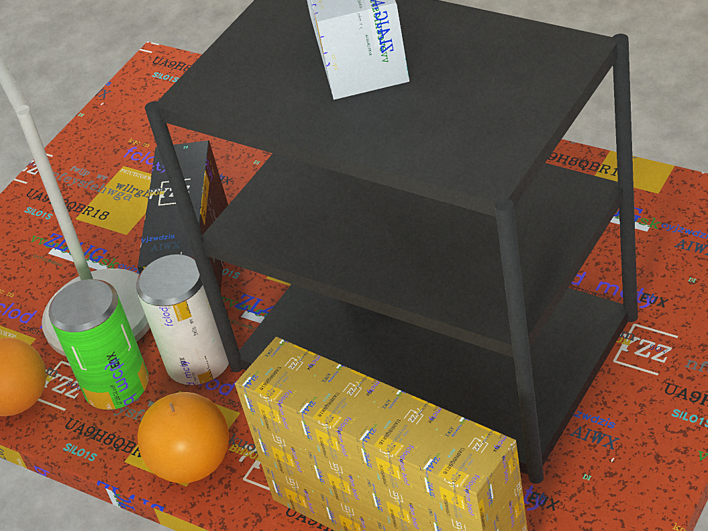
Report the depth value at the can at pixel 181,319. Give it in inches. ~53.9 in
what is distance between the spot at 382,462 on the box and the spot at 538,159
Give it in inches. ~10.4 in
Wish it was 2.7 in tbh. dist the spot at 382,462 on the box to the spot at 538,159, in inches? ~10.4 in
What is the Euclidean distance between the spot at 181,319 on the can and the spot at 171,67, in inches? ~21 in
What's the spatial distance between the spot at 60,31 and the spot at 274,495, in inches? ~92 in
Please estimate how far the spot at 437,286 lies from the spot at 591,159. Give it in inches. ~15.9 in
